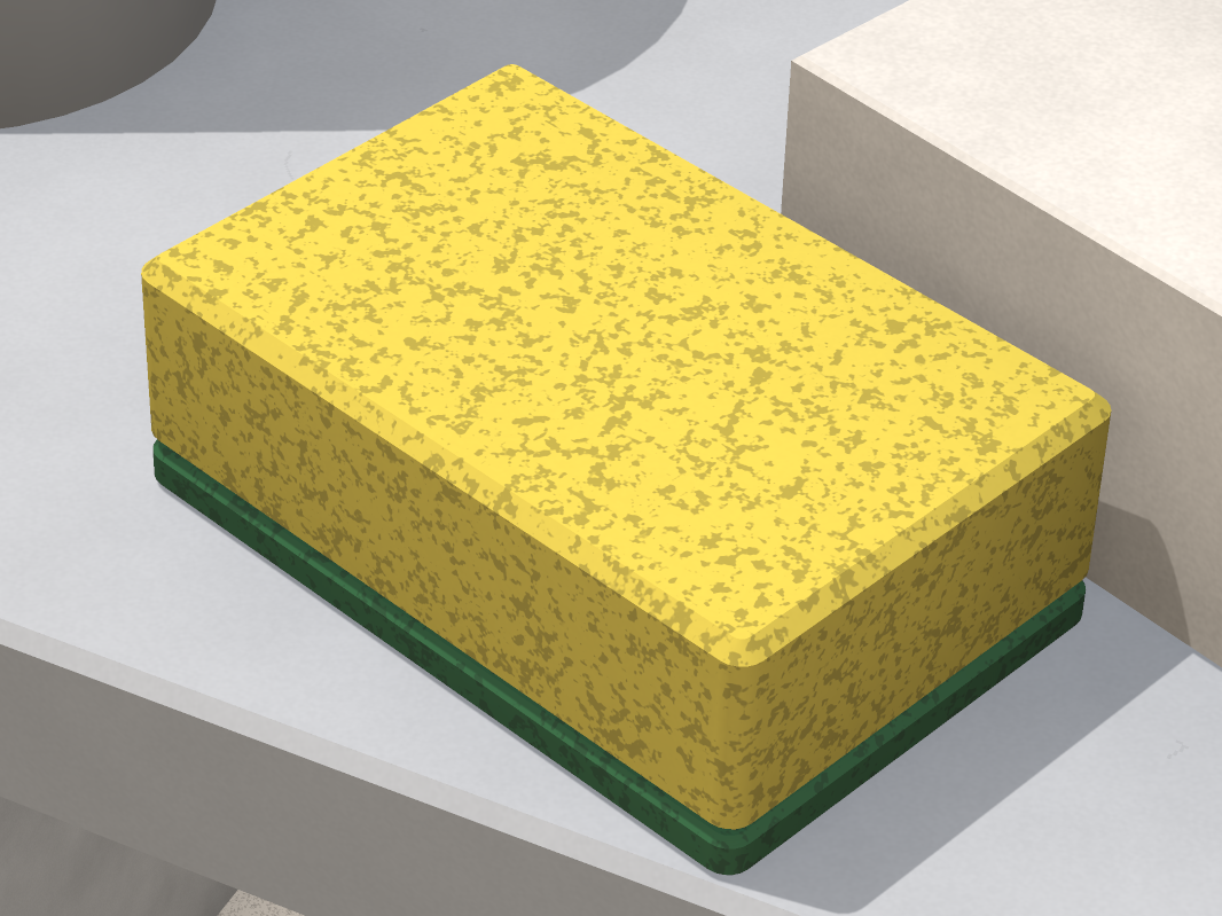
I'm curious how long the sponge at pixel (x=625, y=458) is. 4 inches
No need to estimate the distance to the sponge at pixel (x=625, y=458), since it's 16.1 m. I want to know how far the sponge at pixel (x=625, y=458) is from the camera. Roughly 16.1 inches. The 16.1 m figure must have the wrong number or unit.
